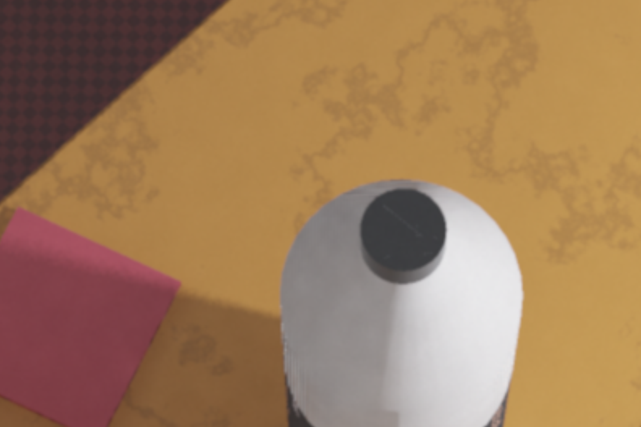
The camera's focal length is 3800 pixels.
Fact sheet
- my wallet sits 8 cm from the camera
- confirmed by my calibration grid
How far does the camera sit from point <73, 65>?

264 cm

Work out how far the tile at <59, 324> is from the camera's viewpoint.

161 cm

